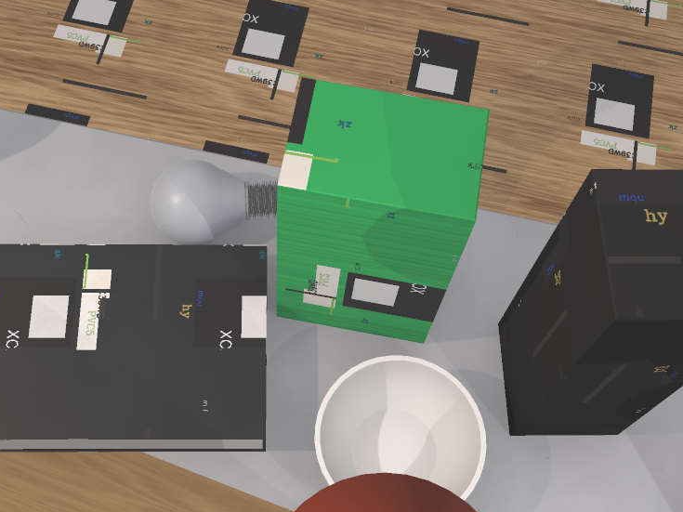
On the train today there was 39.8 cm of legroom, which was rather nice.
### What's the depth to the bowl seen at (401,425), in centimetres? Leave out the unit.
58.1

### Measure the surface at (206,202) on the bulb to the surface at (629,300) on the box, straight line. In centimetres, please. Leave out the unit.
27

